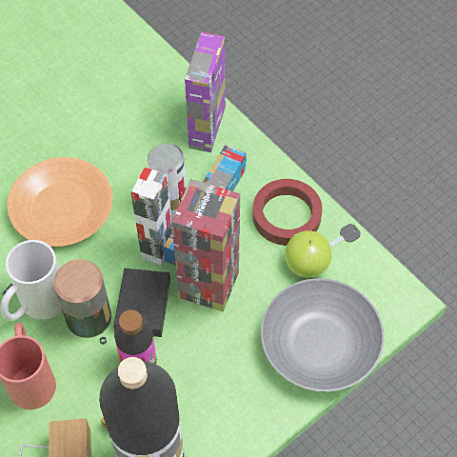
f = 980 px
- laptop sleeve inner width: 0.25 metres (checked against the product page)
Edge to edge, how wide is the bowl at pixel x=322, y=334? About 0.17 metres.
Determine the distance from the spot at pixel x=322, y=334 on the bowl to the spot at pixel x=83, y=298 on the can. Just about 0.35 metres.
